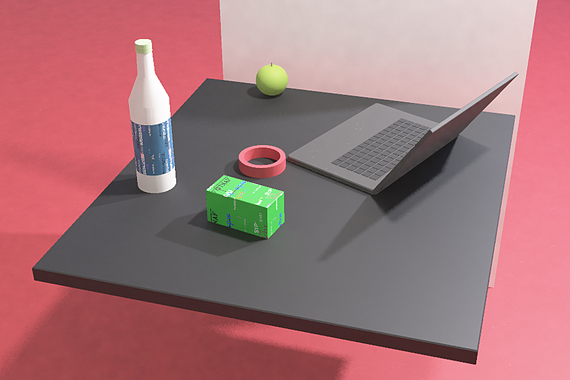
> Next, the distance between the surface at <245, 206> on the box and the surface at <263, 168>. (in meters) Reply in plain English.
roughly 0.2 m
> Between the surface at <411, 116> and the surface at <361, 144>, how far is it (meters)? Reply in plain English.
roughly 0.18 m
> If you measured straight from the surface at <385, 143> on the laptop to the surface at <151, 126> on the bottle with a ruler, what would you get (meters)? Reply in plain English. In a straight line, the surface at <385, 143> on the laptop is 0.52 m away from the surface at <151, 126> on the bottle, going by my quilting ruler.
You said it's 0.52 m.
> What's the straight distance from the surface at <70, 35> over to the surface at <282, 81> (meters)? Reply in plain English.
Straight line: 2.35 m.
